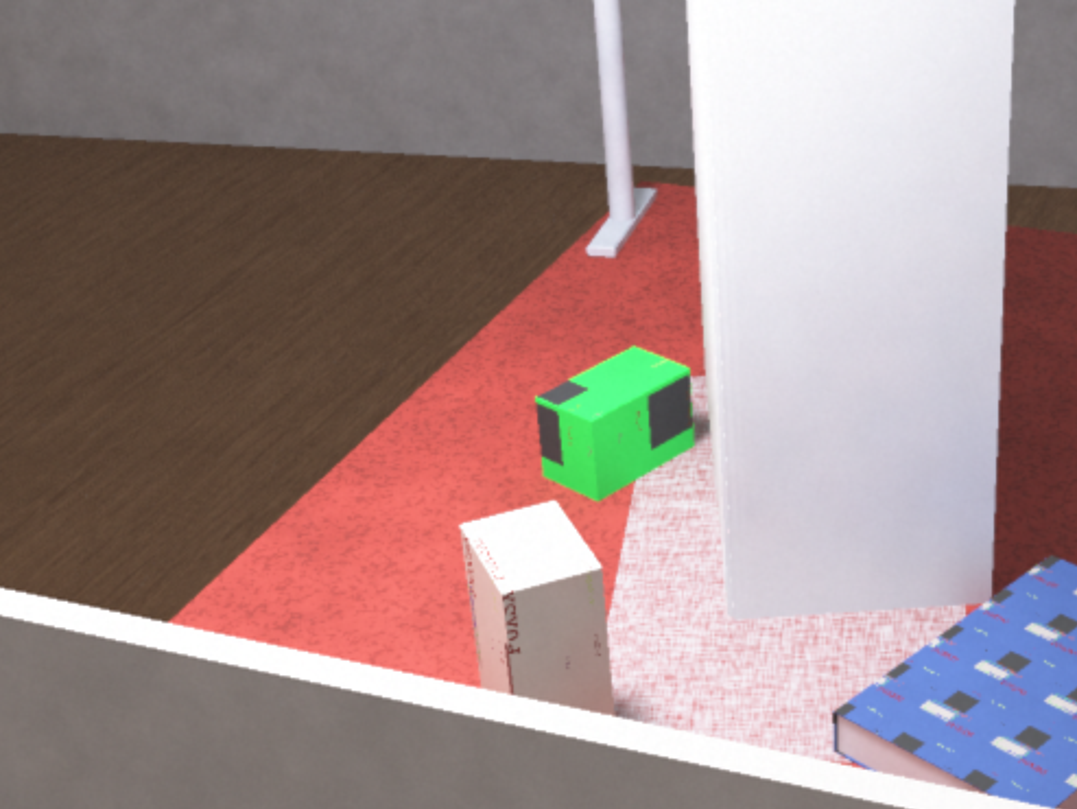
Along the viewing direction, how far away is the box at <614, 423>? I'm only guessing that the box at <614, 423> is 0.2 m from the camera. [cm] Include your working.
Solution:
True span ≈ 13.7 cm
Edges: (542, 461), (688, 386)
Span in the image = √((688 − 542)² + (461 − 386)²) = 164 px
Focal length ≈ 1970 px
Depth = focal length × true span ÷ span in the image = 1970 × 13.7 ÷ 164 = 164.6 cm
